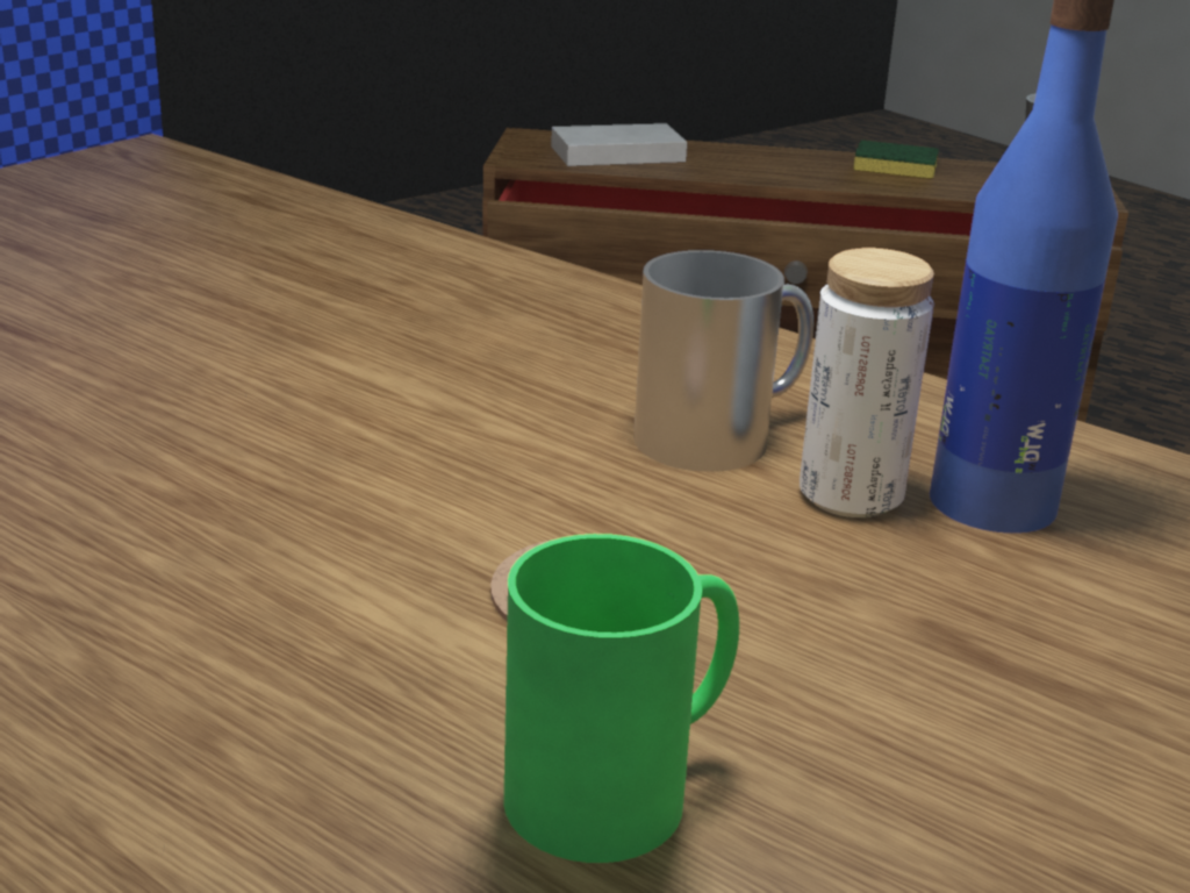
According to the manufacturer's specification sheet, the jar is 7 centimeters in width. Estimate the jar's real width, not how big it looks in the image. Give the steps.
Physical size ≈ 7.0 cm, as given
So the width is 7.0 cm.
